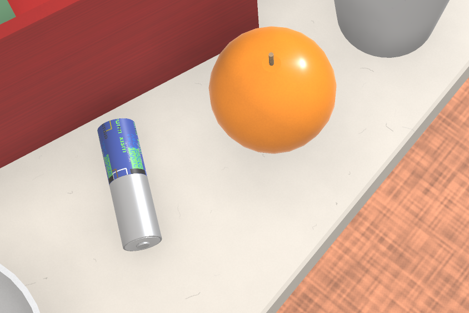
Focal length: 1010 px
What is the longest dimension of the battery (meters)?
0.073
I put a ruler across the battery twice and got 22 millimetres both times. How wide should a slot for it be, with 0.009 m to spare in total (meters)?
0.031
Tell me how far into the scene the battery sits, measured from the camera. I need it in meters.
0.573
